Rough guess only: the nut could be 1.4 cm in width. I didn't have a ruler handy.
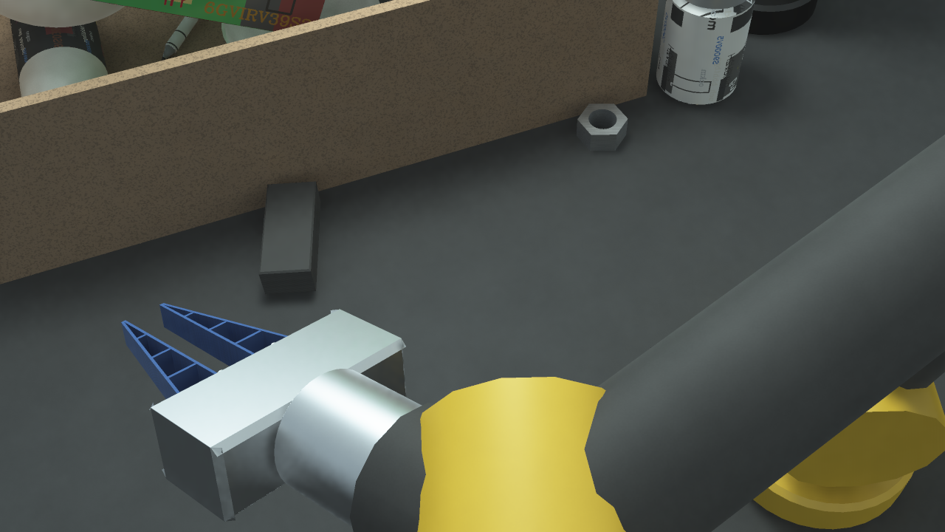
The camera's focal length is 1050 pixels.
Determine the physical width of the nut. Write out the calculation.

Depth ≈ 91.7 cm
Opposite edges: (576, 127), (626, 127)
Span in pixels = 626 - 576 = 50 px
Actual span = depth · span in pixels / focal length = 91.7 · 50 / 1050 = 4.4 cm
